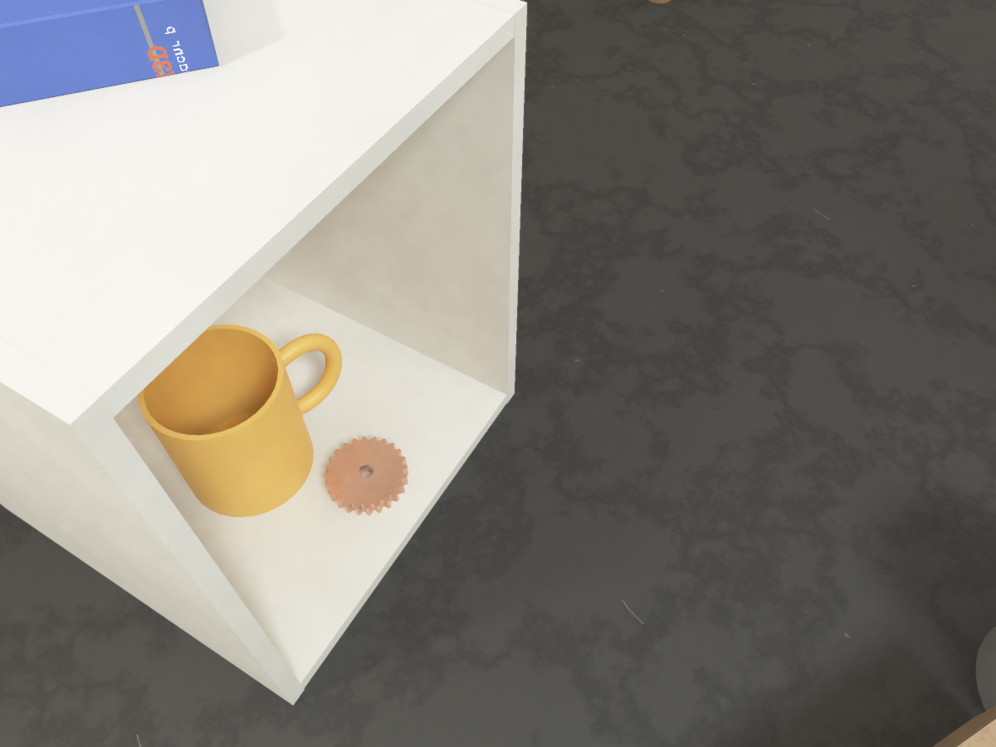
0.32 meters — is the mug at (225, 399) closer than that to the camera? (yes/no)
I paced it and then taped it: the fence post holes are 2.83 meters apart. No
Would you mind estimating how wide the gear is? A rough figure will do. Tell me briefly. Somewhere near 0.05 meters.
